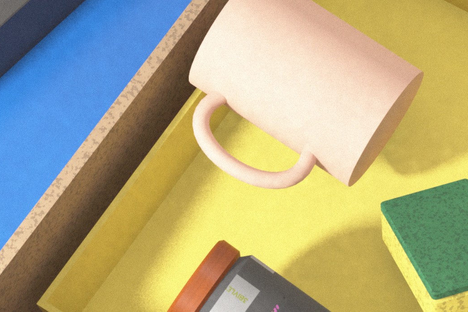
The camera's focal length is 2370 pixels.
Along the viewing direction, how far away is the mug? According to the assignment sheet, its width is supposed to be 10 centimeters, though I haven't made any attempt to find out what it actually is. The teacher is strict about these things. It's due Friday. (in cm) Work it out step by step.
Real size ~ 12.7 cm
Opposite edges: (201, 43), (377, 156)
Apparent size = sqrt((377 - 201)**2 + (156 - 43)**2) = 209 px
Distance = focal length * real size / apparent size = 2370 * 12.7 / 209 = 144.0 cm
